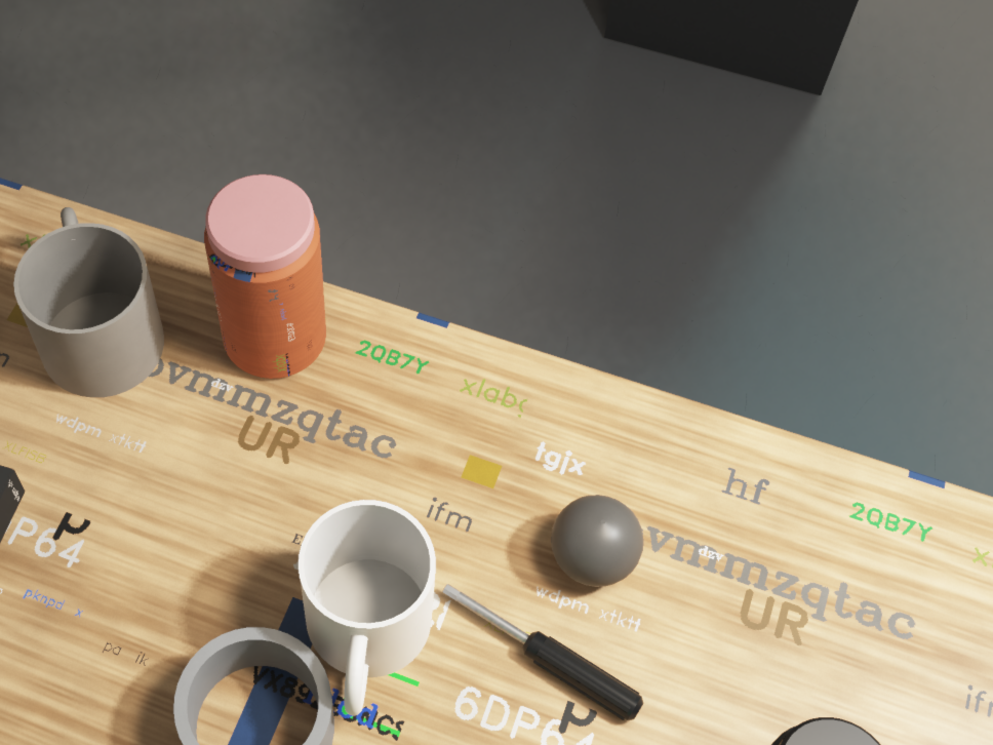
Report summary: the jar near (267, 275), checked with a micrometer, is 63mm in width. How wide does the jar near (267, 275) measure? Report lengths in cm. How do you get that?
Physical span: about 6.3 cm (given)
Answer: 6.3 cm
